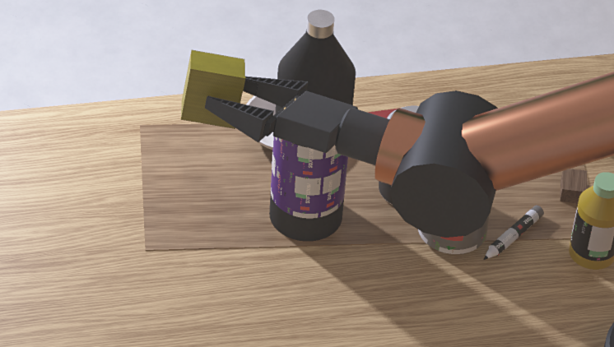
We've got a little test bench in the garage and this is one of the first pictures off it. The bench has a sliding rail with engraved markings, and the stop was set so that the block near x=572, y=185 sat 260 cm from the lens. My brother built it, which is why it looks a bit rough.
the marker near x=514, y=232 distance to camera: 255 cm.
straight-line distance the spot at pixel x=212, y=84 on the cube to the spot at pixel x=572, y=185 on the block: 56 cm.
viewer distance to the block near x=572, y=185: 260 cm.
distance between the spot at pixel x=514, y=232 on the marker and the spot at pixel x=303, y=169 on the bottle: 28 cm.
